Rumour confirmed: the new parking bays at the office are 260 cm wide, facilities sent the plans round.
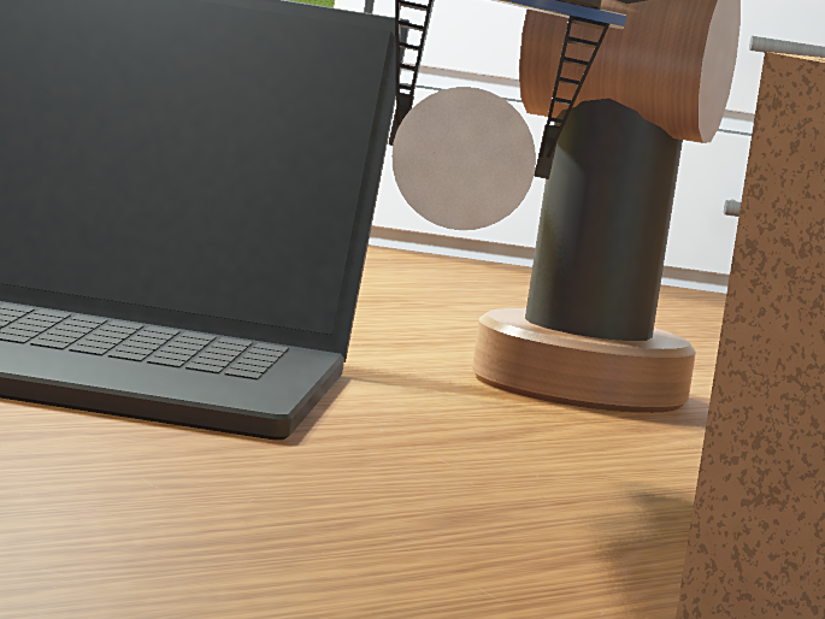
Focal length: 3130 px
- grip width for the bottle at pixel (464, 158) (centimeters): 6
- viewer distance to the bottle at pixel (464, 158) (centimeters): 130
